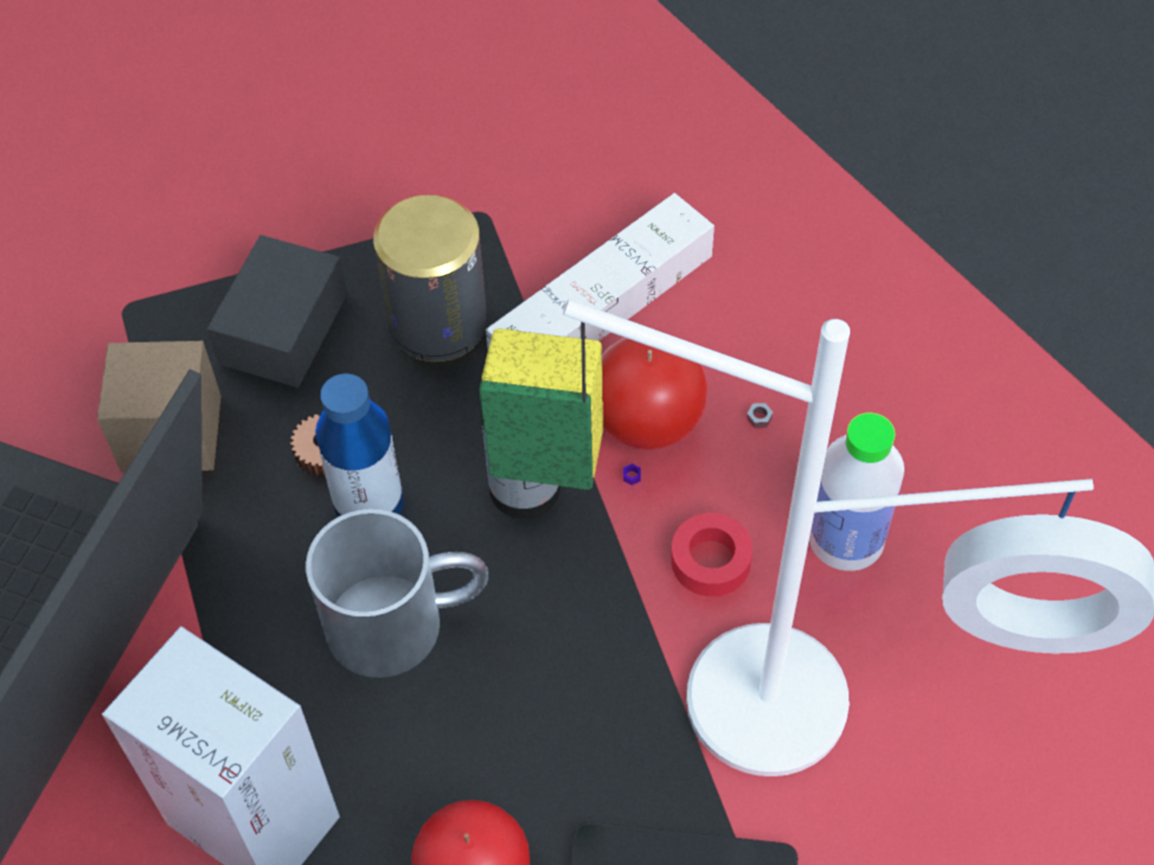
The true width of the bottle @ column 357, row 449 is 4.7 cm.
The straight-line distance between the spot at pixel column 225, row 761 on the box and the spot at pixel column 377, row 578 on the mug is 27.1 cm.
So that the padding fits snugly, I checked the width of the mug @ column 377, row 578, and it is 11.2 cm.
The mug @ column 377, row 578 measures 11.2 cm across.
